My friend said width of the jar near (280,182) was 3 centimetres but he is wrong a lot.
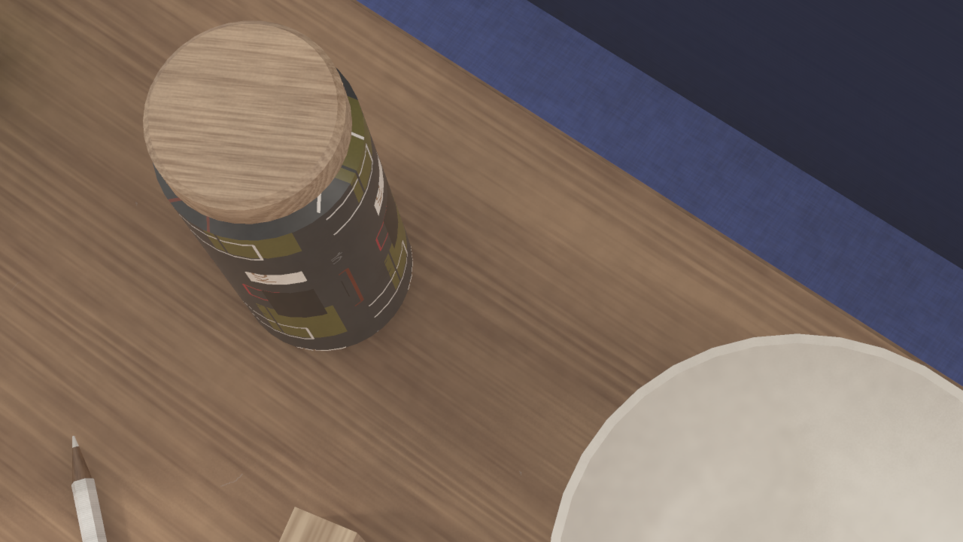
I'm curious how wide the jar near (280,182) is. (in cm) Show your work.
Depth ≈ 47.8 cm
Edge pixels: (202, 245), (366, 124)
Apparent size = sqrt((366 - 202)^2 + (245 - 124)^2) = 204 px
Focal length ≈ 1670 px
Physical size = depth * apparent size / focal length = 47.8 * 204 / 1670 = 5.8 cm
